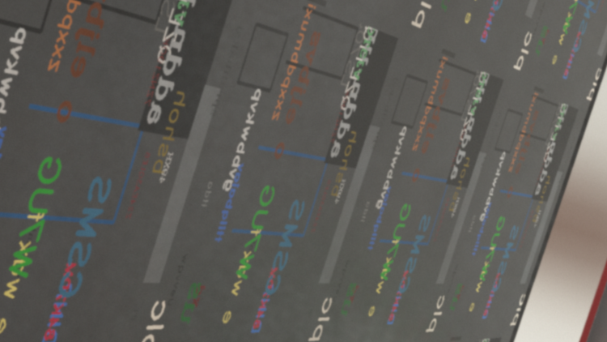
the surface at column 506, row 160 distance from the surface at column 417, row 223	0.08 meters
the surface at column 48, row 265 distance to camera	0.34 meters
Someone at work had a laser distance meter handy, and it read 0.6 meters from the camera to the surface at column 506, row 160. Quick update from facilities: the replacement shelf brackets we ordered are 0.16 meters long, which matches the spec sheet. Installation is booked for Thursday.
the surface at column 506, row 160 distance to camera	0.6 meters
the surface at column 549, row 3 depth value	0.59 meters
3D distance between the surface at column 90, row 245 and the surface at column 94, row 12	0.06 meters
